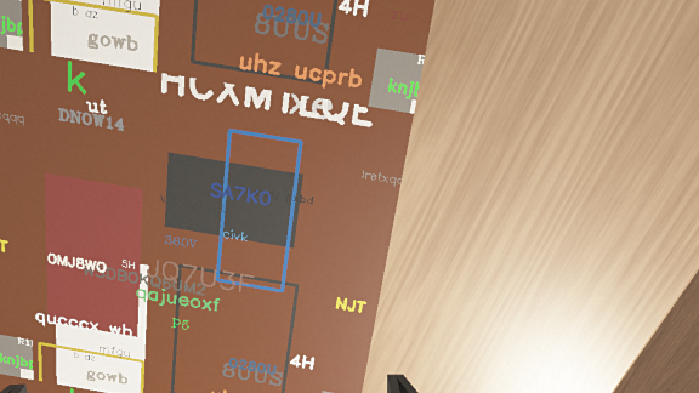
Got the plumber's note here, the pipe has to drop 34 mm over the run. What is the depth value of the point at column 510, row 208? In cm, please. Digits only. 30.2
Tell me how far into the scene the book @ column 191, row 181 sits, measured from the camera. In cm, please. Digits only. 27.8
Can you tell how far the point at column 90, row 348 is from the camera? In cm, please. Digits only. 31.2
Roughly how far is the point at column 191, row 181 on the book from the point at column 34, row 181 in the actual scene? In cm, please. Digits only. 6.3
